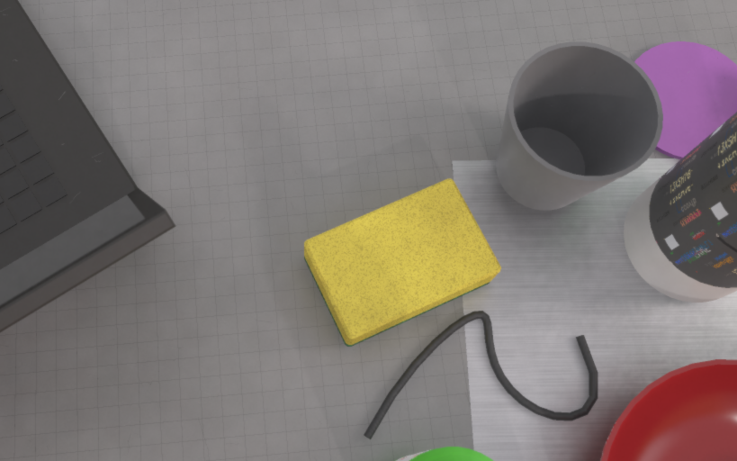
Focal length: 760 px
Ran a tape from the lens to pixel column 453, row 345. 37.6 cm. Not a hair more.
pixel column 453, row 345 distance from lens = 37.6 cm
